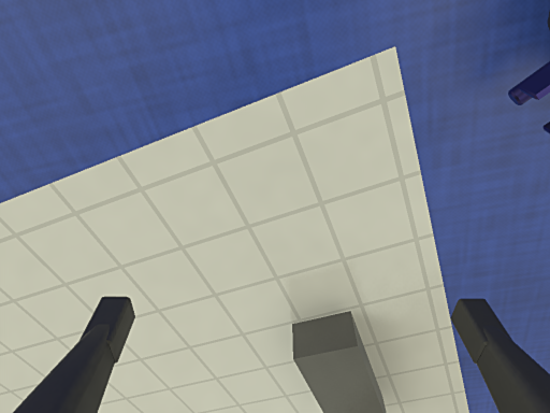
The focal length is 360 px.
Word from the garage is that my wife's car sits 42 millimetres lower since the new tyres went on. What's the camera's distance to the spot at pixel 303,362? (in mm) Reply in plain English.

The range from the camera to the spot at pixel 303,362 is 142 millimetres.

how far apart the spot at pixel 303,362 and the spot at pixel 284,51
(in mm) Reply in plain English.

Straight-line distance, the spot at pixel 303,362 to the spot at pixel 284,51: 112 millimetres.

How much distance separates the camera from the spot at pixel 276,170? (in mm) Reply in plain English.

The camera is separated from the spot at pixel 276,170 by 113 millimetres.

